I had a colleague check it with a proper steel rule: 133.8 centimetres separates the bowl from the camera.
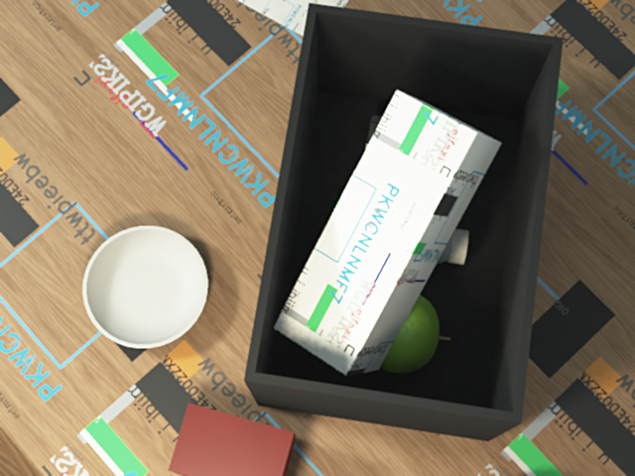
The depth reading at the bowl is 133.8 centimetres.
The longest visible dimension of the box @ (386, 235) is 28 centimetres.
